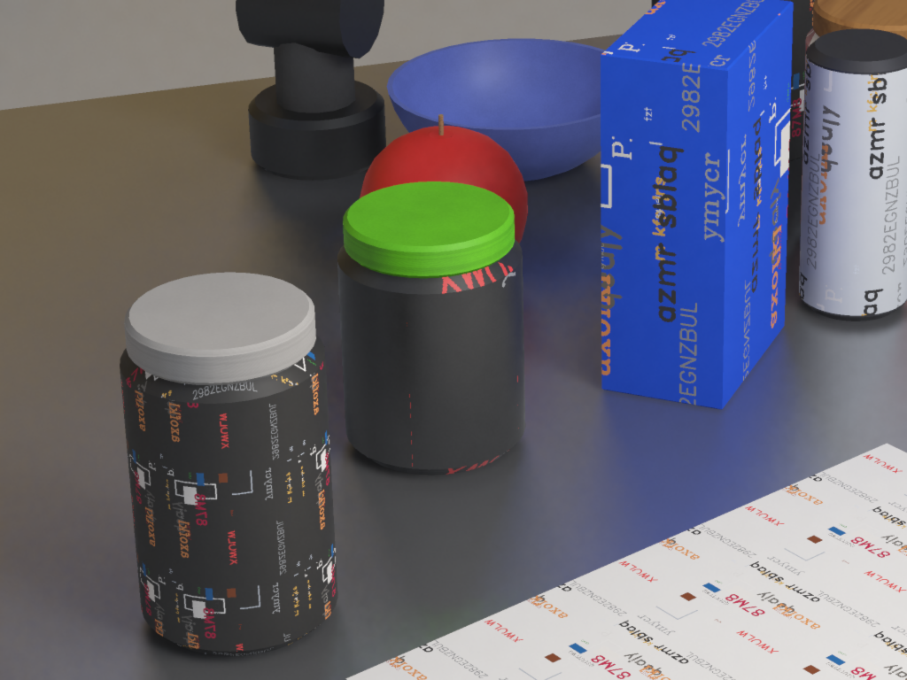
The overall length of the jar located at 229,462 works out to 6 inches.
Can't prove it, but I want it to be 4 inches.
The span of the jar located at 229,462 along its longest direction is 6 inches.
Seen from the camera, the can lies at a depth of 52 inches.
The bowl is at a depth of 63 inches.
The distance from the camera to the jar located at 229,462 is 42 inches.
